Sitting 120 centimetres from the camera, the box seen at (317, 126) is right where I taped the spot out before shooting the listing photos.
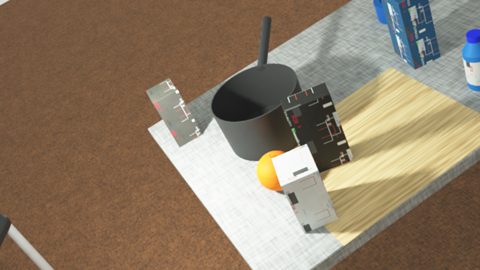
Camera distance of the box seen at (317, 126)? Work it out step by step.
Distance from the camera ≈ 120.0 cm (your figure)
Answer: 120.0 cm
